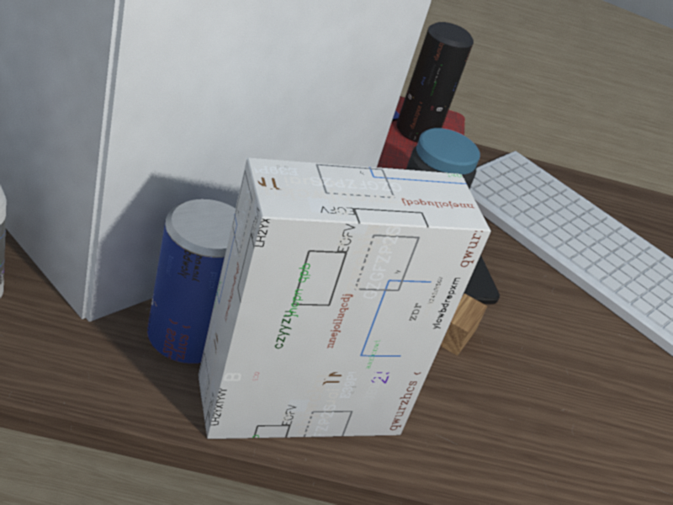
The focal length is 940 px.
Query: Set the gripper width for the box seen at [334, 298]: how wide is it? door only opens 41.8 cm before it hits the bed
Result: 16.9 cm
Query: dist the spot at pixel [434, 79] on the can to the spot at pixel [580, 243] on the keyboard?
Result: 24.2 cm
